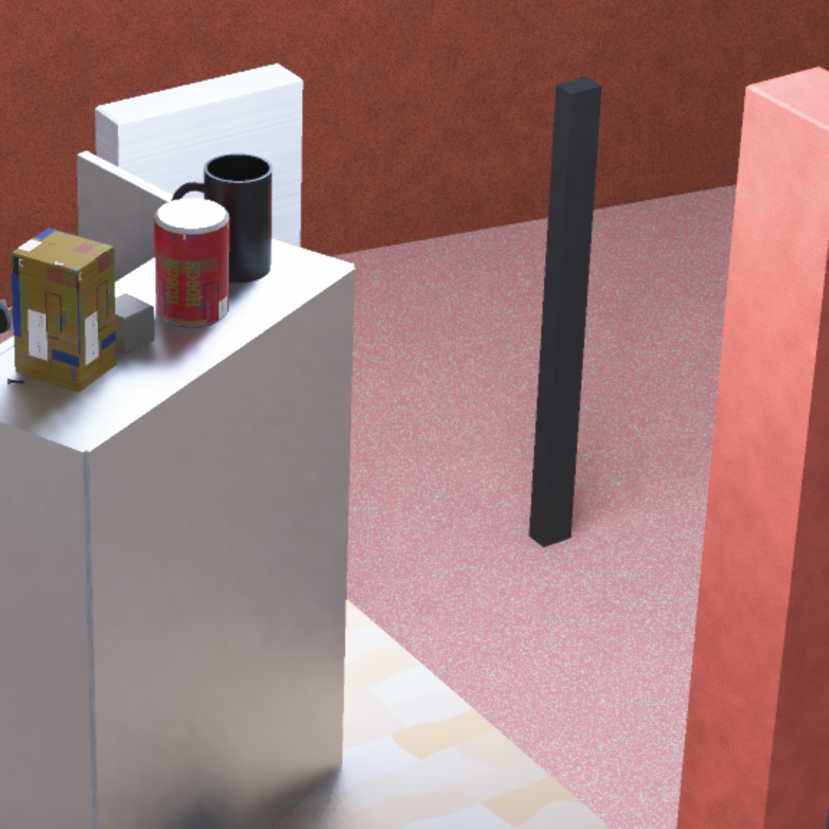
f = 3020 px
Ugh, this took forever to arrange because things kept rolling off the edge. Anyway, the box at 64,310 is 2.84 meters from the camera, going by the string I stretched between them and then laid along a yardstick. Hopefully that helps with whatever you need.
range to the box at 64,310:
2.84 meters
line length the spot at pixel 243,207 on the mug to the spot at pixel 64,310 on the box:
0.28 meters
